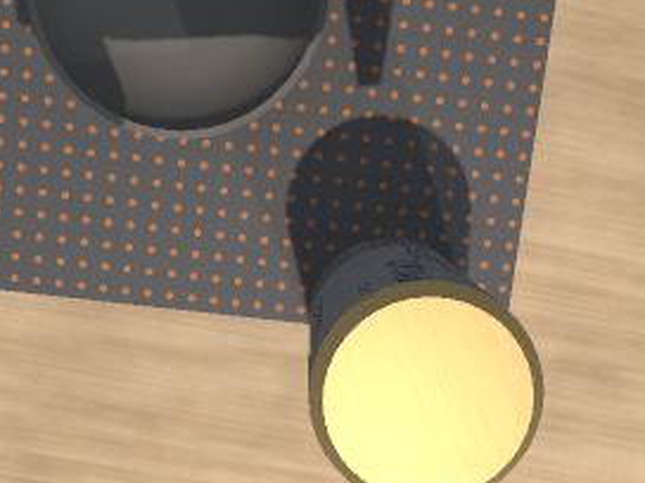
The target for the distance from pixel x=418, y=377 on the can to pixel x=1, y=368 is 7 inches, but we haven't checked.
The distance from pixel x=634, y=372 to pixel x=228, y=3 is 9 inches.
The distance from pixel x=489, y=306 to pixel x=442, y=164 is 5 inches.
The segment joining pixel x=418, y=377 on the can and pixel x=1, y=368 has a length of 8 inches.
